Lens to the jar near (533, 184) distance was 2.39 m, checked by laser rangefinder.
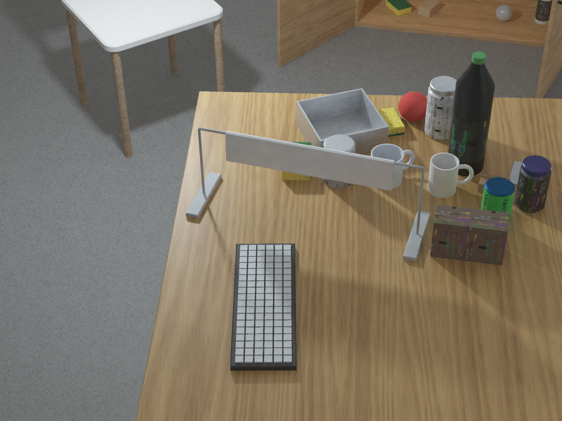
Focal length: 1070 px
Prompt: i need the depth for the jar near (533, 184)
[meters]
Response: It's 2.39 m away.

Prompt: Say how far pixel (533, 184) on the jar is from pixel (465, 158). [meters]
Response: 0.19 m

